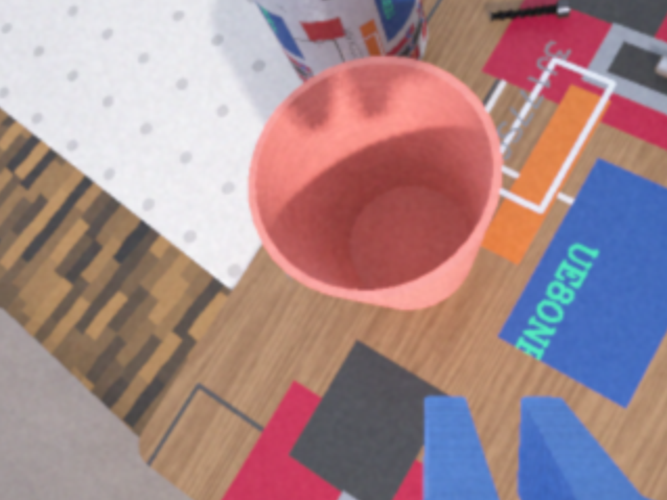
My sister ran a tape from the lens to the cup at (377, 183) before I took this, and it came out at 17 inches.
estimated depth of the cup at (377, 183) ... 17 inches.
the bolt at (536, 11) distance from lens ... 17.6 inches.
